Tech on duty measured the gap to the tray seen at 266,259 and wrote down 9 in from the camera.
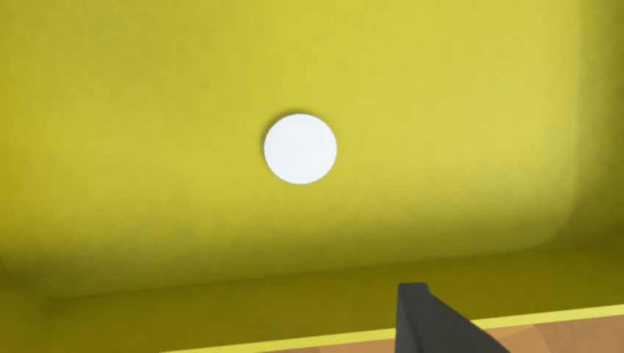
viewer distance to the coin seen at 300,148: 8 in
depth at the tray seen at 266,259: 9 in
